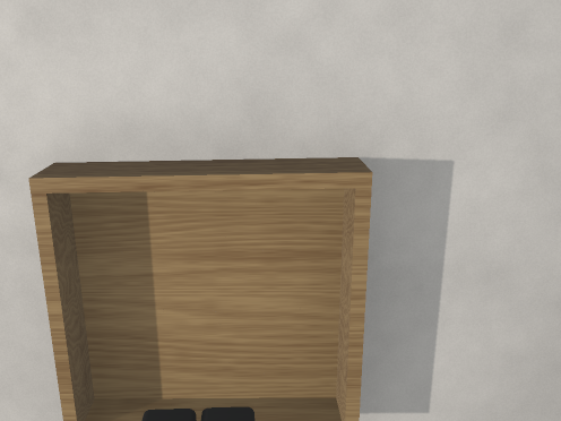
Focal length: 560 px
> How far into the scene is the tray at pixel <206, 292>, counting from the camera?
About 25.9 centimeters.
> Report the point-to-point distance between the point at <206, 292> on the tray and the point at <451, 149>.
About 12.6 centimeters.
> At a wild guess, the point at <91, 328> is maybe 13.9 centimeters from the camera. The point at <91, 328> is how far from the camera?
About 26.1 centimeters.
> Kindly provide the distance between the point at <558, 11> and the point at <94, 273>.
About 22.4 centimeters.
